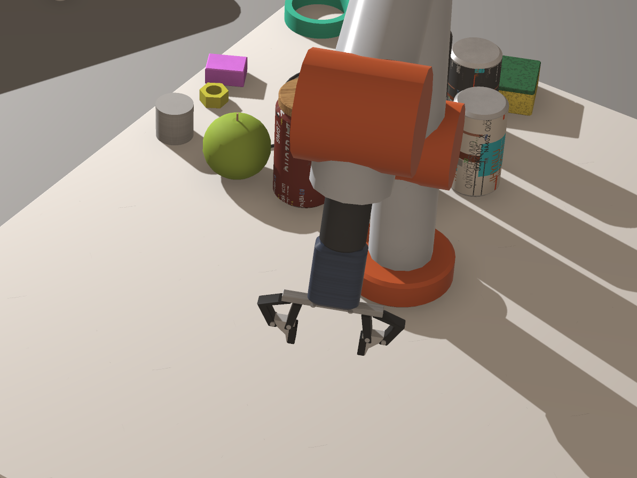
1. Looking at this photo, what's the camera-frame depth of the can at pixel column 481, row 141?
2.4 m or so.
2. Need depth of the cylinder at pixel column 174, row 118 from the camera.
About 2.49 m from the camera.
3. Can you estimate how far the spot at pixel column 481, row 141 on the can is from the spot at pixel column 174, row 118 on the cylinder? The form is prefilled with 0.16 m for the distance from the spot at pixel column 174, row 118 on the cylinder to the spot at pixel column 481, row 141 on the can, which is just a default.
It's about 0.38 m.
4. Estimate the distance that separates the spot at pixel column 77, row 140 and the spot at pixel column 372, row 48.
I'd say 1.86 m.
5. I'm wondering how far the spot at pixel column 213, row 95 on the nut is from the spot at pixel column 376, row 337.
Estimated: 0.8 m.
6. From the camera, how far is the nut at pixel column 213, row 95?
That's 2.57 m.
